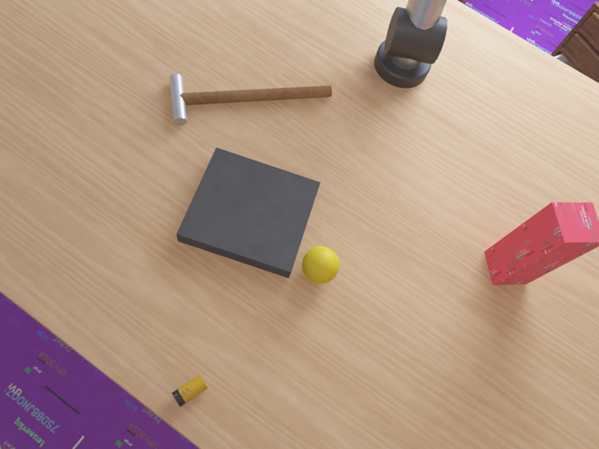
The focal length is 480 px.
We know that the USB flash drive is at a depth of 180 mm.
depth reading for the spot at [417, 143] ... 1037 mm
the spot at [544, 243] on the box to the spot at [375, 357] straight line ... 335 mm
